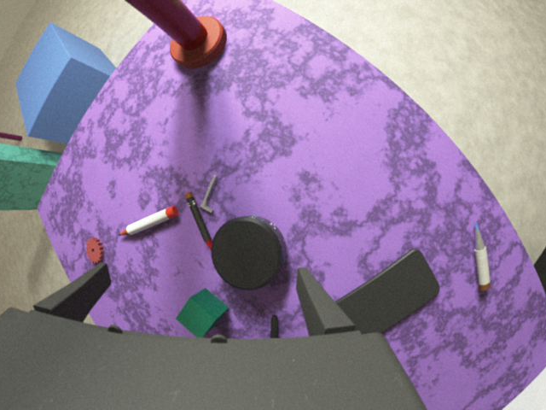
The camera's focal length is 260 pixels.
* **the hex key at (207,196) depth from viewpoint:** 32.6 cm
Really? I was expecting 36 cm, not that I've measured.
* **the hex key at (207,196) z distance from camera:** 32.6 cm
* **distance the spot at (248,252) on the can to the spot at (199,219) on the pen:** 8.6 cm
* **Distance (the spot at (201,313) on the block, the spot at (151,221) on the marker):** 14.5 cm
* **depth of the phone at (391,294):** 27.2 cm
